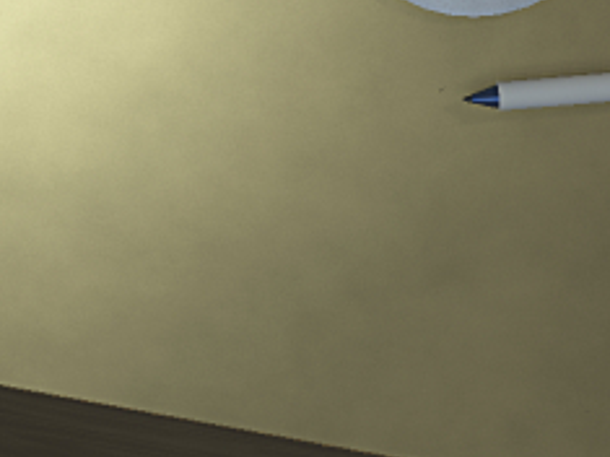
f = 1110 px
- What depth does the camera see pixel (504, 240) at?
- 40.9 cm
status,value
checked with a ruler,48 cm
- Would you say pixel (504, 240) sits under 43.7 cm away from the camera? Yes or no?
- no
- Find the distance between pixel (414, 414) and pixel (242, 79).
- 17.5 cm
